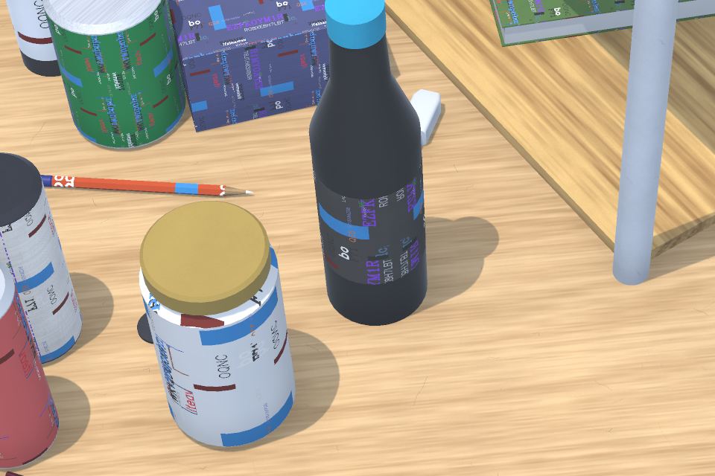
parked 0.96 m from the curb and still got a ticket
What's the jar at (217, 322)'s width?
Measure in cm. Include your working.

Depth ~ 97.9 cm
Opposite edges: (152, 339), (284, 307)
Size in pixels = sqrt((284 - 152)**2 + (339 - 307)**2) = 136 px
Focal length ~ 1860 px
Physical size = depth * size in pixels / focal length = 97.9 * 136 / 1860 = 7.2 cm
